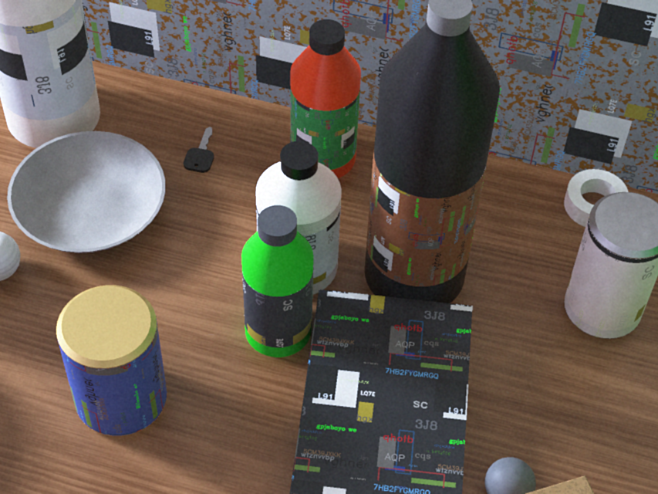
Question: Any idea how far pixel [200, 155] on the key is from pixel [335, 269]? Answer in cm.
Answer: Approx. 18.3cm.

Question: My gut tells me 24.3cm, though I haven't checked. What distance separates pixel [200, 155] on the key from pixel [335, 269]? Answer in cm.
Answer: Approx. 18.3cm.

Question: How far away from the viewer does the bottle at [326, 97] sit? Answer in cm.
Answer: Approx. 110.2cm.

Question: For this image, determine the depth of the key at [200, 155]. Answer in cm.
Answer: Approx. 120cm.

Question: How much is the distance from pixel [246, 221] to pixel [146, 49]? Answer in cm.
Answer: Approx. 45.9cm.

